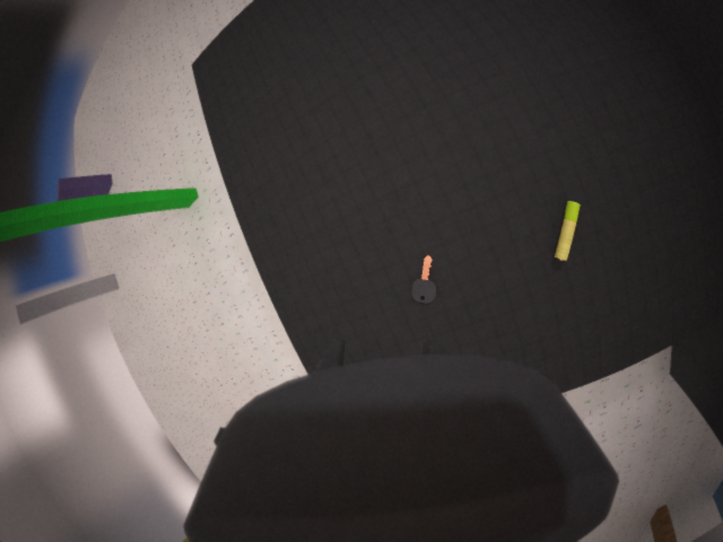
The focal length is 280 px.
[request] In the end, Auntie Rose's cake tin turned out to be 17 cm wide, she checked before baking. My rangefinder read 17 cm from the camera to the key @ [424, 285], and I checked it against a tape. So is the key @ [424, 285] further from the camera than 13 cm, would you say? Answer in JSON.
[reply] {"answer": true}
